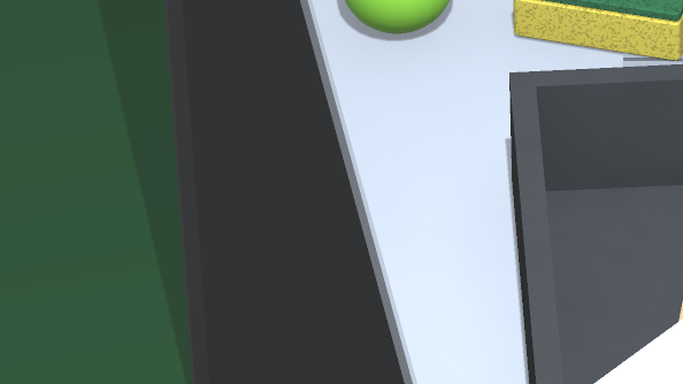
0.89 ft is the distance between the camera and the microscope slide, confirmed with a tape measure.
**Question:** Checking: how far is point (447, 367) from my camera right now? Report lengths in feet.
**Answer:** 10

